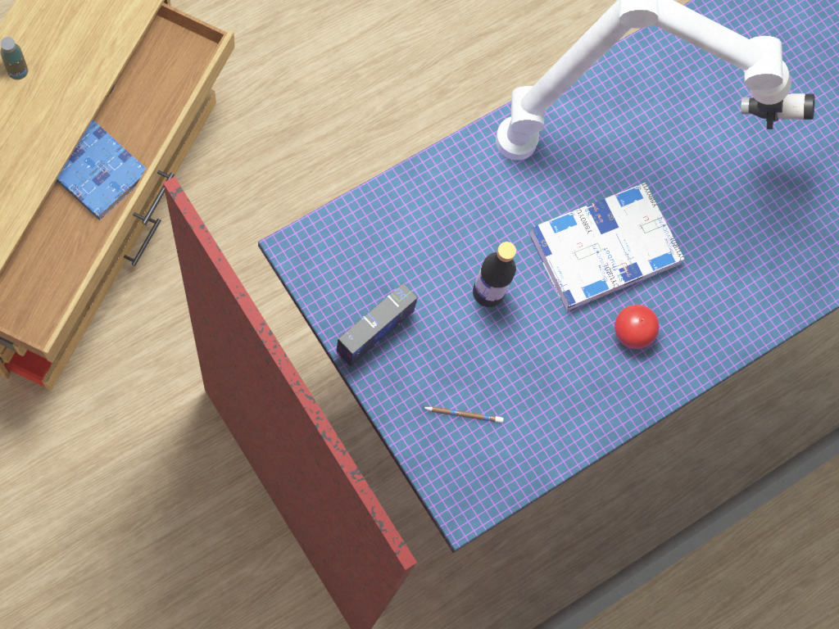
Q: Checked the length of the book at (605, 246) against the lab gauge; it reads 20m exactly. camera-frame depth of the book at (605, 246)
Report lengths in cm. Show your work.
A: 20m can't be right, so I'll go by the picture.
Actual span ~ 24.6 cm
Edges: (547, 270), (664, 222)
Apparent span = sqrt((664 - 547)**2 + (270 - 222)**2) = 126 px
Focal length ~ 1470 px
Depth = focal length * actual span / apparent span = 1470 * 24.6 / 126 = 287.0 cm
